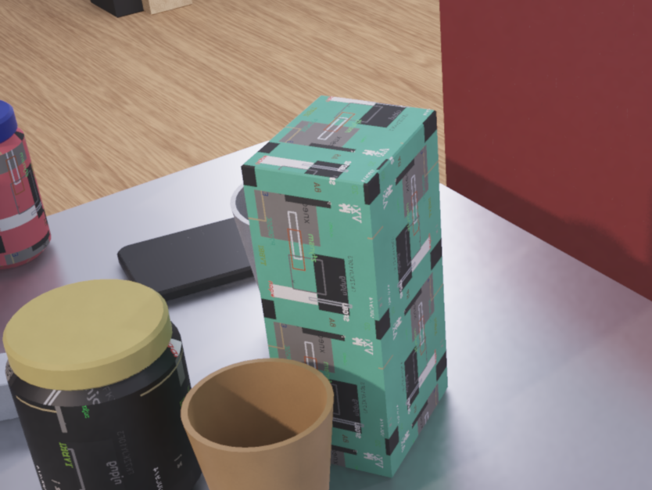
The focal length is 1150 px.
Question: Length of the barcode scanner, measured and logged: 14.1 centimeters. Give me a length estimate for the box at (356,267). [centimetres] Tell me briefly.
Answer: Estimated 19.1 centimetres.

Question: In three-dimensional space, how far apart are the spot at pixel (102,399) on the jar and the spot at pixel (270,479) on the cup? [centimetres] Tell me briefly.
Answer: Straight line: 8.9 centimetres.

